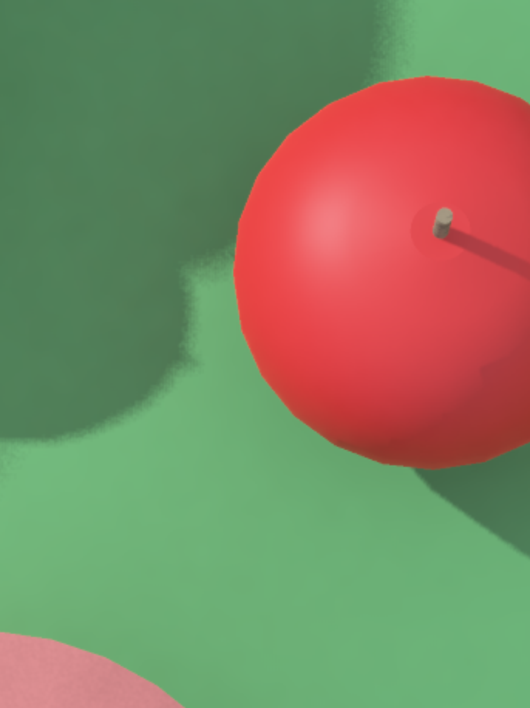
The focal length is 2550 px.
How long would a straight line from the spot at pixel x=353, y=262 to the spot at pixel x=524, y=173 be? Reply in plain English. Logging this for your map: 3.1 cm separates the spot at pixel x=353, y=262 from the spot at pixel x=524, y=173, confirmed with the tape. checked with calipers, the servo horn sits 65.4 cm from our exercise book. 3.1 cm
